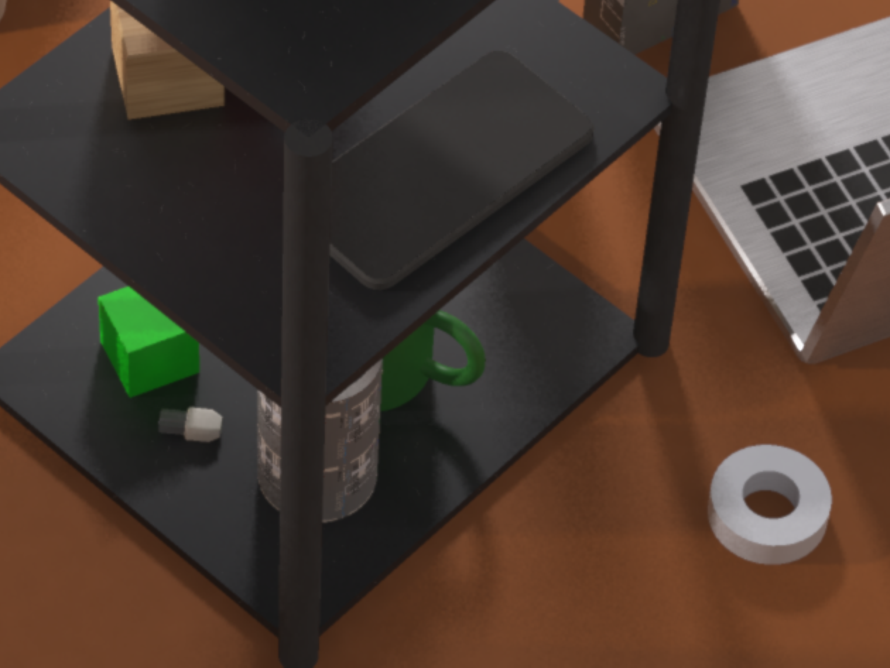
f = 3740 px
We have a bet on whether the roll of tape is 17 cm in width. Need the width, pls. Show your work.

Depth ≈ 205.7 cm
Edge pixels: (711, 494), (828, 515)
Size in the image = sqrt((828 - 711)^2 + (515 - 494)^2) = 119 px
Real size = depth * size in the image / focal length = 205.7 * 119 / 3740 = 6.5 cm
